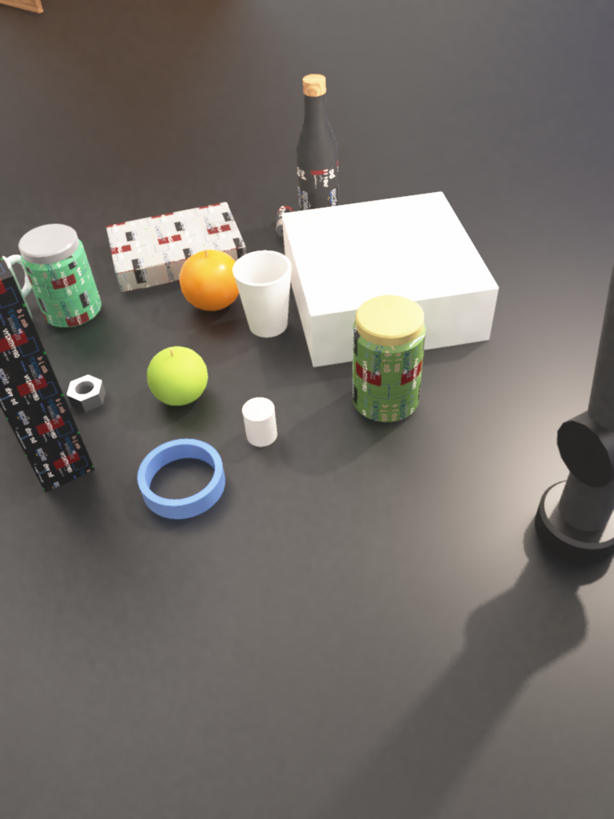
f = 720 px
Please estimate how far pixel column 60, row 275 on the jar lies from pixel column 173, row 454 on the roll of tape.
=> 29.9 cm.
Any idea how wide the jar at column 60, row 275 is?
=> 7.8 cm.
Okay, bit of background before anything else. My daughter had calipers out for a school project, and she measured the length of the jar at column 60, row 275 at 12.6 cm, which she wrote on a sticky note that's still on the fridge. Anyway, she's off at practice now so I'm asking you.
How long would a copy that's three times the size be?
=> 37.8 cm.
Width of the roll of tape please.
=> 8.2 cm.
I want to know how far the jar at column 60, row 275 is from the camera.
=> 85.4 cm.
